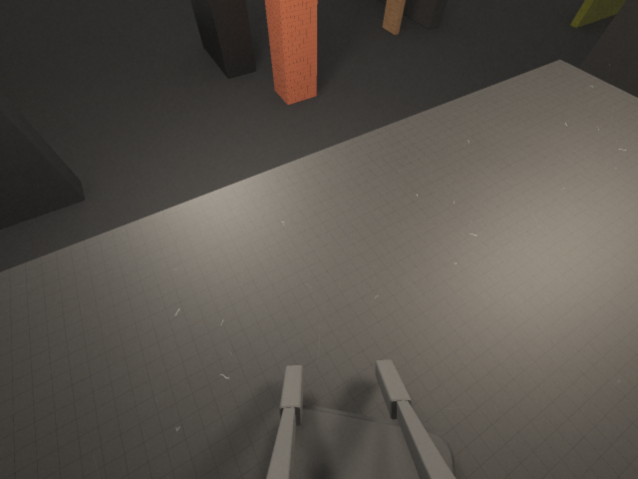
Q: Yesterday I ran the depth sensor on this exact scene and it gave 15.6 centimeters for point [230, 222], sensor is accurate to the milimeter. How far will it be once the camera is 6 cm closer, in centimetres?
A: 9.6 cm
